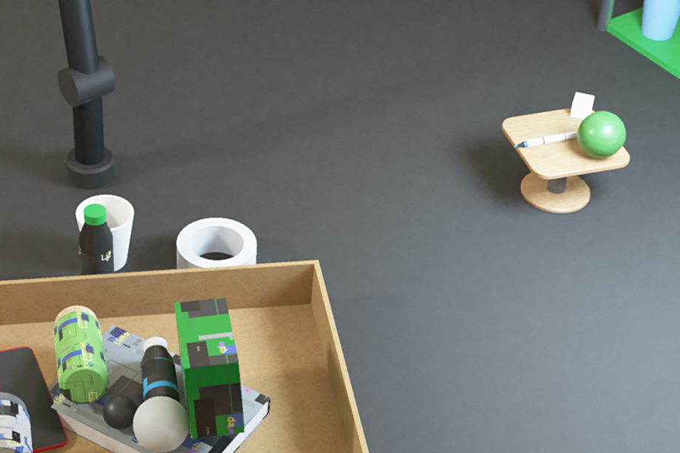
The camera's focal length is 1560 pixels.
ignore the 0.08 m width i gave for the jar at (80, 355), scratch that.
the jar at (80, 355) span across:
0.06 m
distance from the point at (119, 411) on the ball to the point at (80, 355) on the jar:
0.08 m
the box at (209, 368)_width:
0.07 m
